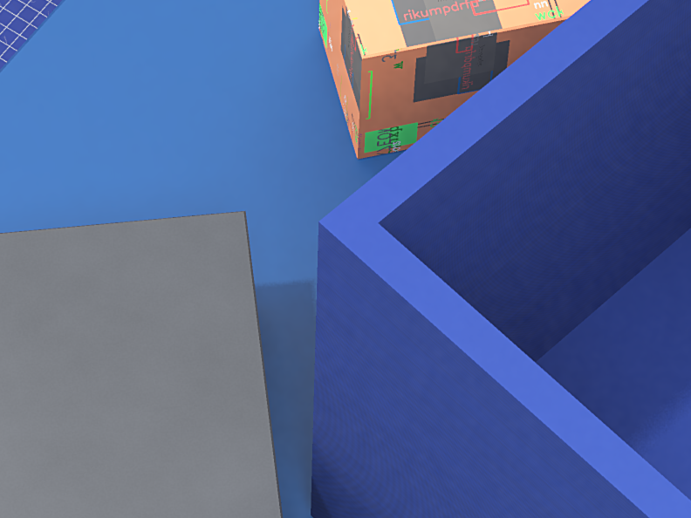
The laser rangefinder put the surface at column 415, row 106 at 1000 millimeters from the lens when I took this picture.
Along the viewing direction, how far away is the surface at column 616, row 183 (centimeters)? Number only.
92.7
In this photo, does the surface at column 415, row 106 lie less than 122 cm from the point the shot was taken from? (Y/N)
Y
